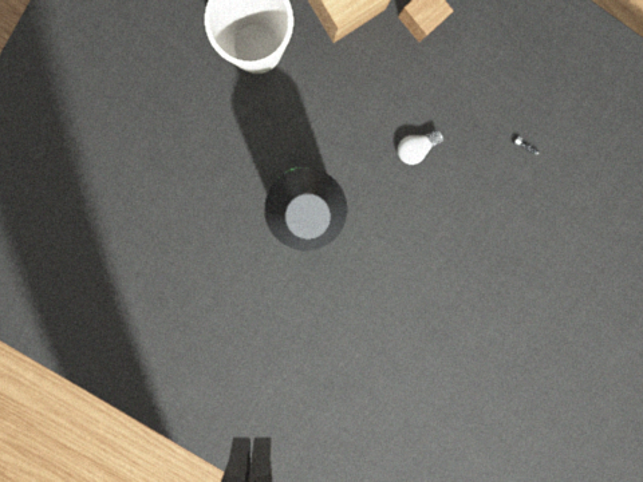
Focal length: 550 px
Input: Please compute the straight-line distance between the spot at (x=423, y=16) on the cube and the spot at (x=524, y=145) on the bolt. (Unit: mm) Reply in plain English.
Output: Straight-line distance, the spot at (x=423, y=16) on the cube to the spot at (x=524, y=145) on the bolt: 166 mm.
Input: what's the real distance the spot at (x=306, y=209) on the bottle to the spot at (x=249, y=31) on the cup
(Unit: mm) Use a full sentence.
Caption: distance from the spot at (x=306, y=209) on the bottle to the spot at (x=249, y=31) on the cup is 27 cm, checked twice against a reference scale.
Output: The straight-line distance between the spot at (x=306, y=209) on the bottle and the spot at (x=249, y=31) on the cup is 270 mm.
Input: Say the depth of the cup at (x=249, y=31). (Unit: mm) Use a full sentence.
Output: The distance from the camera to the cup at (x=249, y=31) is 561 mm.
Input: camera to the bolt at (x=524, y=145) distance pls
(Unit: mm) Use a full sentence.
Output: The distance from the camera to the bolt at (x=524, y=145) is 587 mm.
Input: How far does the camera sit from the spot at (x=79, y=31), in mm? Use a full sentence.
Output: The distance between the lens and the spot at (x=79, y=31) is 556 mm.
